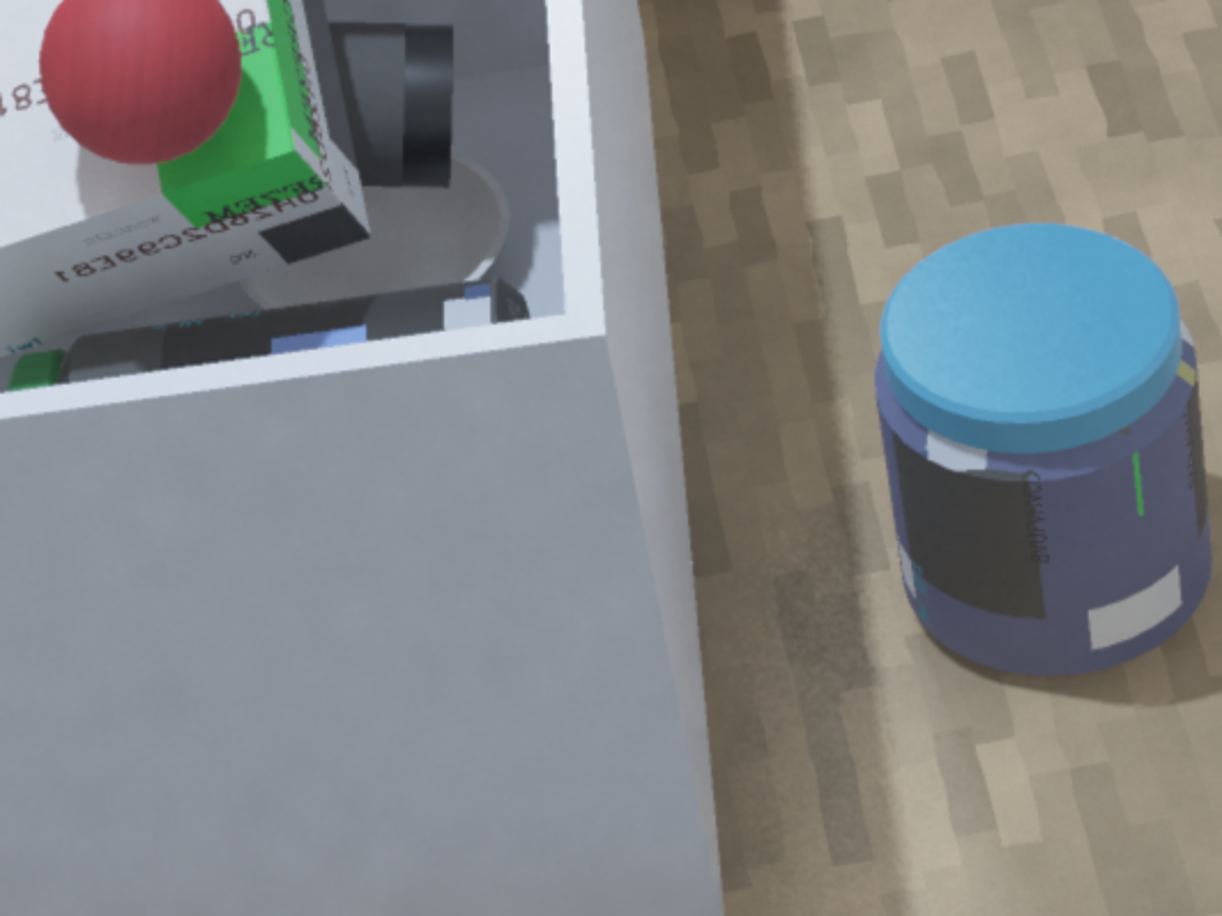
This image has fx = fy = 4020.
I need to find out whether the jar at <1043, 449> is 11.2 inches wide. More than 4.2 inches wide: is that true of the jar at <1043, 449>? No
